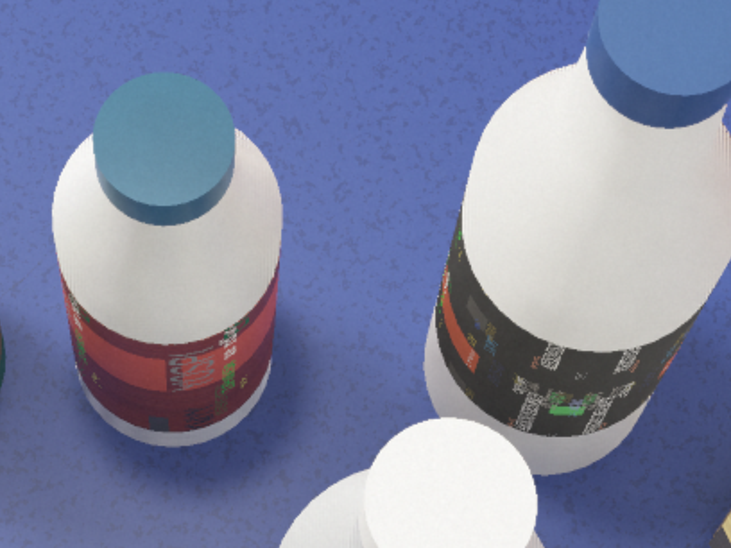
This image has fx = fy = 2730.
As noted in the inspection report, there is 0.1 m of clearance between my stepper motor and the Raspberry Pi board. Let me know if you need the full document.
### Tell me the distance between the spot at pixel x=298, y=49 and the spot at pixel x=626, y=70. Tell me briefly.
It's about 0.26 m.

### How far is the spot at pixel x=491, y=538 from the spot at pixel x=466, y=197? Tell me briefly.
Around 0.14 m.

